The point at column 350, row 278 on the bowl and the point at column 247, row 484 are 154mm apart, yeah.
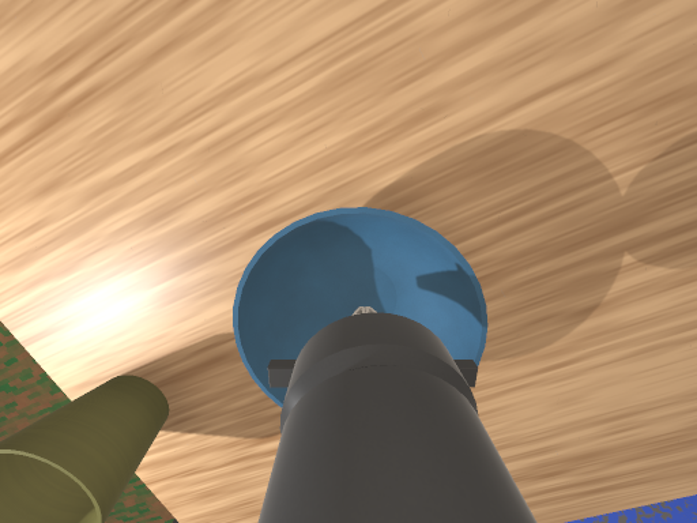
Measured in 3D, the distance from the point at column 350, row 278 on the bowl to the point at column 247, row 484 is 154mm.
